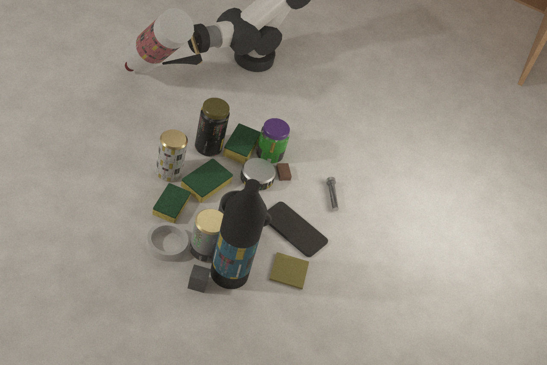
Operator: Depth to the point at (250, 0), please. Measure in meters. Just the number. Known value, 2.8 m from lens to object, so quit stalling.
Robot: 2.8
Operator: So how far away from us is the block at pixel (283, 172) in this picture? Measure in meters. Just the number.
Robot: 2.32
